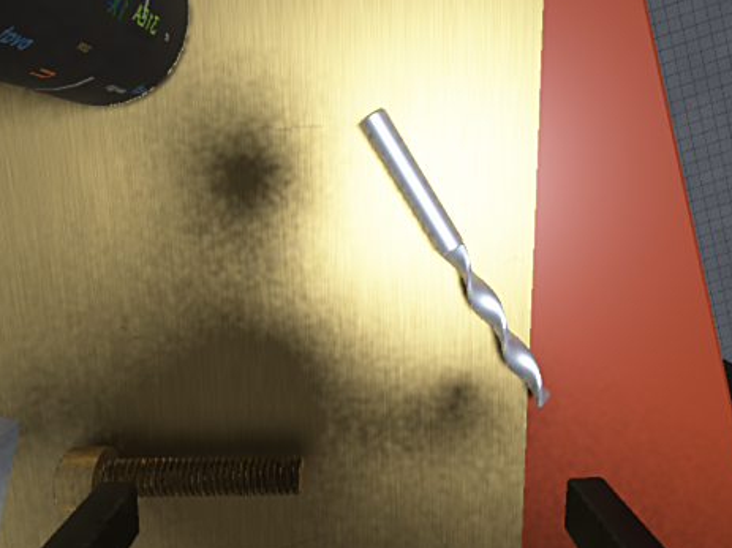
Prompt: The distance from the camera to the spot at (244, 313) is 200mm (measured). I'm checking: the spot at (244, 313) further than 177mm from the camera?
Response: yes

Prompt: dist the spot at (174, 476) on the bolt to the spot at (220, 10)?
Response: 165mm

